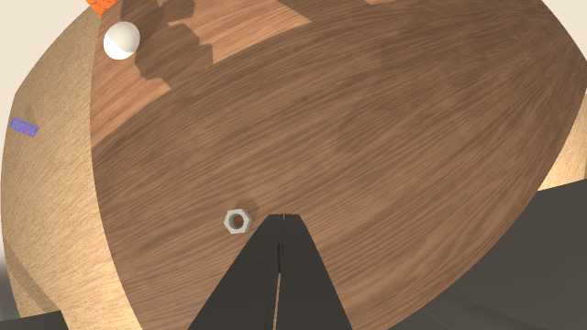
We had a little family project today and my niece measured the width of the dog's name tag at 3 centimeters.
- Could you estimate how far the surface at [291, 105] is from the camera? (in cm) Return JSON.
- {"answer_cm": 21}
